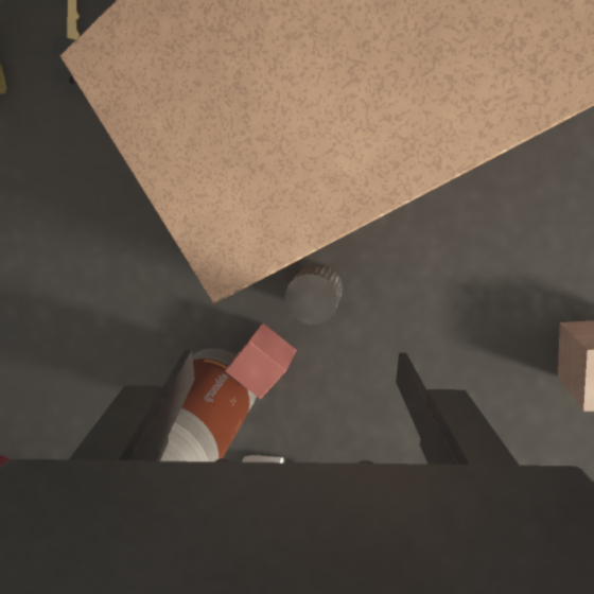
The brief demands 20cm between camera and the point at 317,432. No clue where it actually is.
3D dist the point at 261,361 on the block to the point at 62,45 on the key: 20.6cm
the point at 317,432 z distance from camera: 26.5cm
